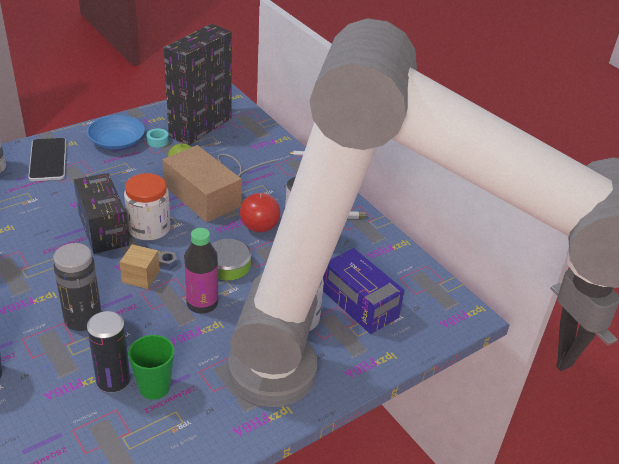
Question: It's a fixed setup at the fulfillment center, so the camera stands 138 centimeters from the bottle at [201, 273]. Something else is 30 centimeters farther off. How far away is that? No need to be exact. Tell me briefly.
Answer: Going by the figure you gave, it's 168 centimeters.

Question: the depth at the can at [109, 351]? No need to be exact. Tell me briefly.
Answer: Depth: 123 centimeters.

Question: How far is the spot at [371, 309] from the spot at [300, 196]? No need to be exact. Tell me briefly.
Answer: It comes to 41 centimeters.

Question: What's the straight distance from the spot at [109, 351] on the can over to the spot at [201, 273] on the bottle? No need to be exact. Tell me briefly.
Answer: Straight line: 23 centimeters.

